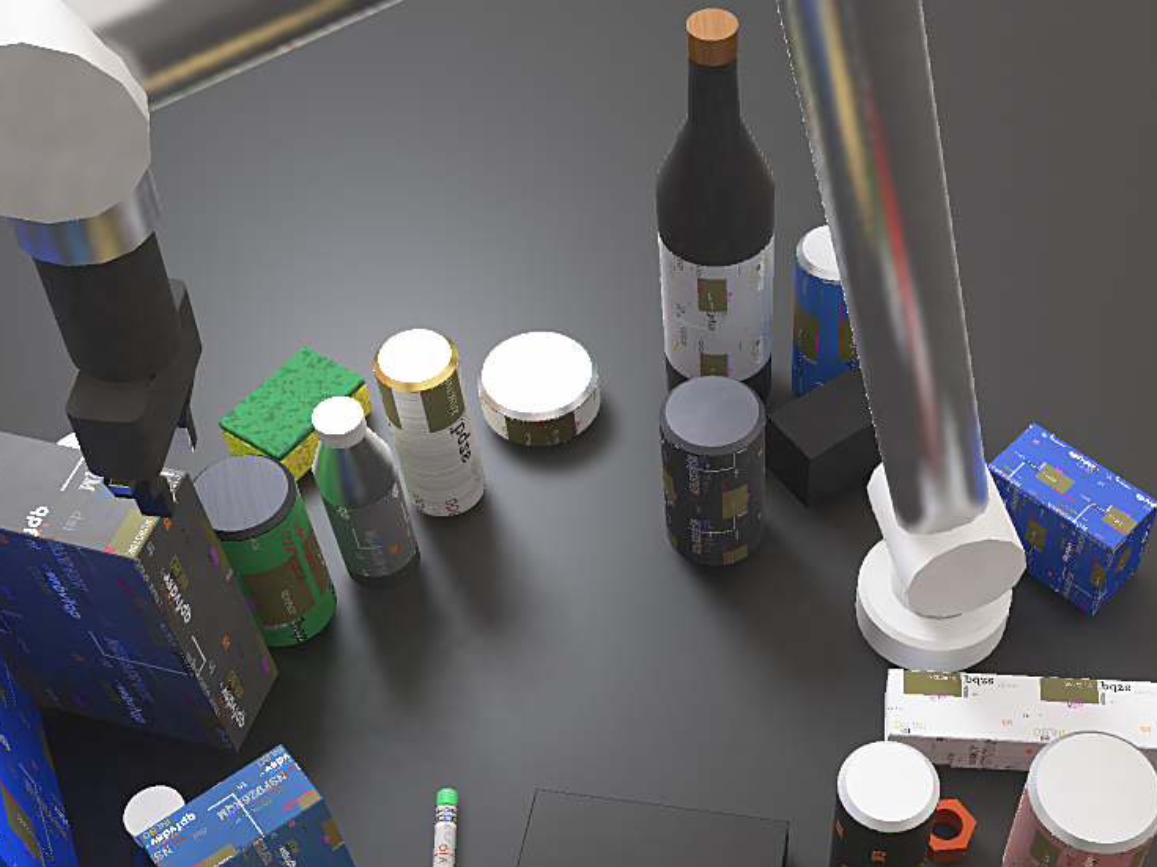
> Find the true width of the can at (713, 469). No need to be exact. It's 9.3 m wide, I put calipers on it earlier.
Roughly 0.06 m. The 9.3 m figure must have the wrong number or unit.
